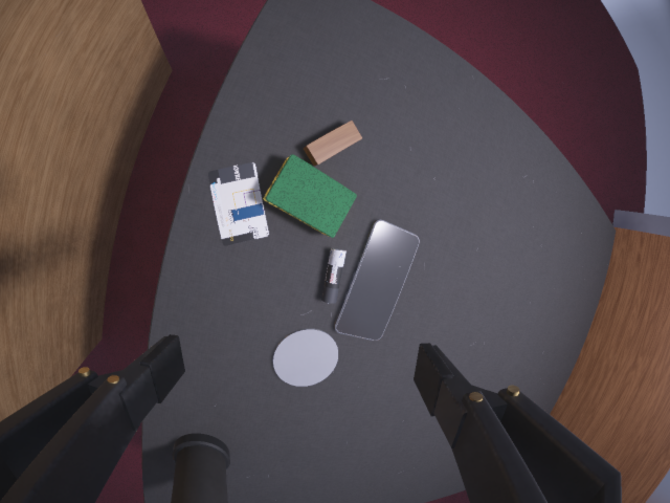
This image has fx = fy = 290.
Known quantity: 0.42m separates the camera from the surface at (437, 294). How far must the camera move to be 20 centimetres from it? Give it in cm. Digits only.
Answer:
22
